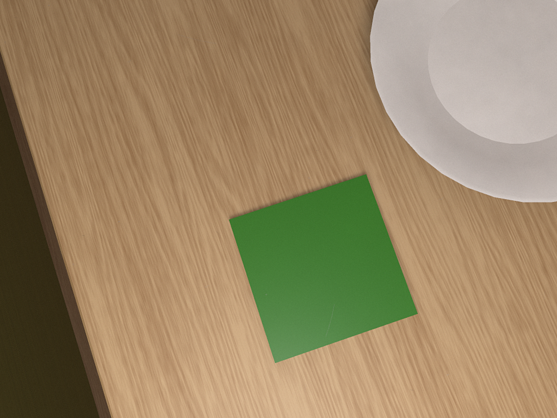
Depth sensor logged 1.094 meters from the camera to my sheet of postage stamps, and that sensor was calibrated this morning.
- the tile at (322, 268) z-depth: 0.319 meters
